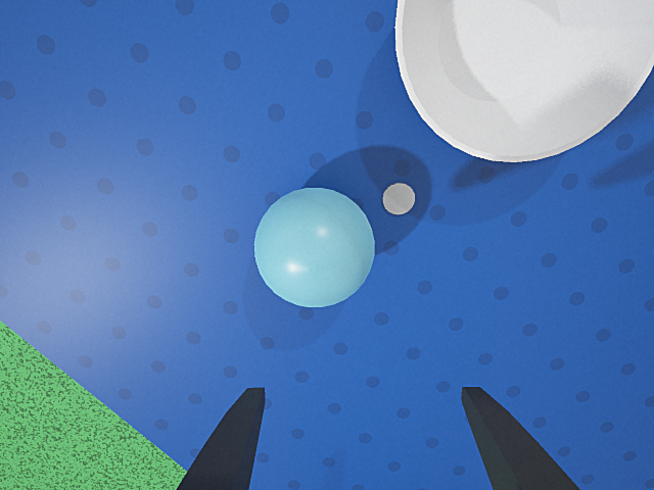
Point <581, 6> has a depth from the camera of 0.214m.
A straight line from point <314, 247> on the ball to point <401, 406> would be 0.172m long.
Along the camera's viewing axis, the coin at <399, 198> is 0.256m out.
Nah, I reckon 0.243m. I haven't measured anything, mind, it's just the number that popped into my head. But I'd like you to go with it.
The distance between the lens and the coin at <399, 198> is 0.256m.
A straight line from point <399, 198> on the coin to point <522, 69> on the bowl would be 0.097m long.
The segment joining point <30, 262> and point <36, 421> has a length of 1.274m.
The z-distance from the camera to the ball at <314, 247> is 0.2m.
